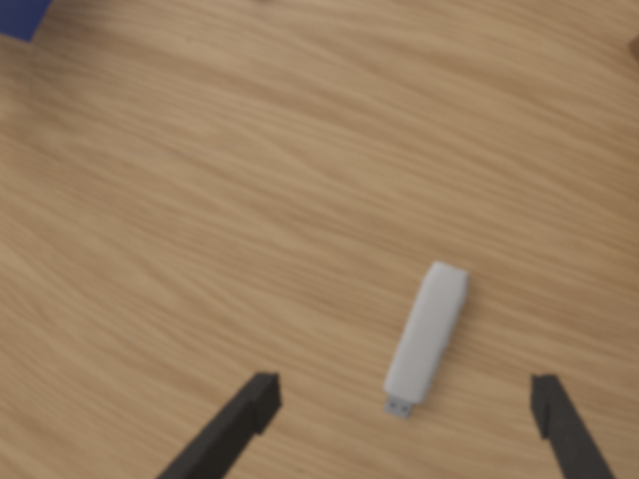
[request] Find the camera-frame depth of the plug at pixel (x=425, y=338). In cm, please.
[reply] 13.5
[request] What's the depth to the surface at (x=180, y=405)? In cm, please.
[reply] 16.5
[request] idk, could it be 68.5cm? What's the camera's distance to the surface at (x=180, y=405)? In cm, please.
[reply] 16.5
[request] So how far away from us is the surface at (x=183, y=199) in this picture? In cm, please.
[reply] 15.6
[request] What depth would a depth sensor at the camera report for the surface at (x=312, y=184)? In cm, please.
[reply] 14.6
